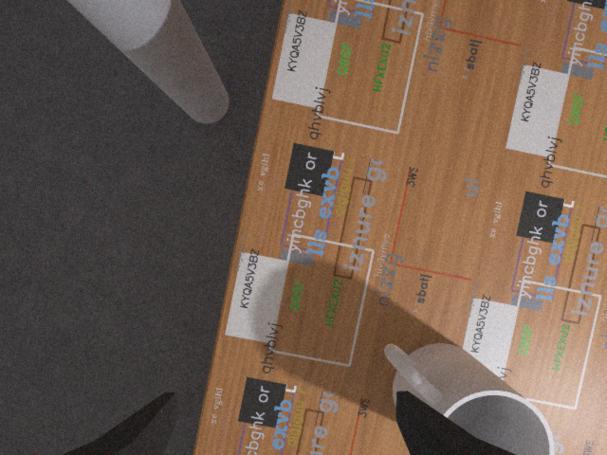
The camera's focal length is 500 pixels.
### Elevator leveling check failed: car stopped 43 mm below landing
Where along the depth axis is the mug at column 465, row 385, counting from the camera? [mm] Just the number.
329

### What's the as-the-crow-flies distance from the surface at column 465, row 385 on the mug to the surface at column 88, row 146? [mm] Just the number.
896

